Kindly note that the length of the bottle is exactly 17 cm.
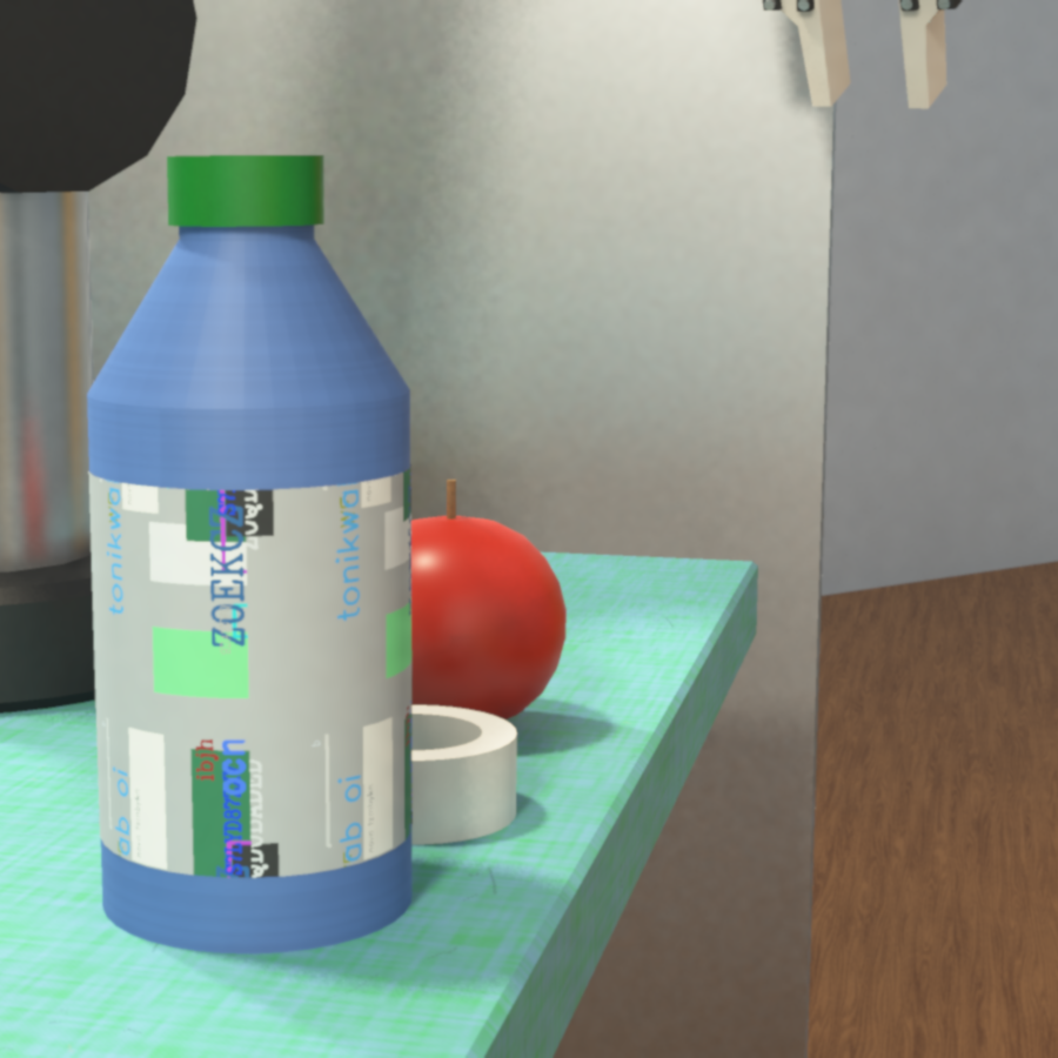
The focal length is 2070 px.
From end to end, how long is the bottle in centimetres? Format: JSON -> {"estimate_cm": 17}
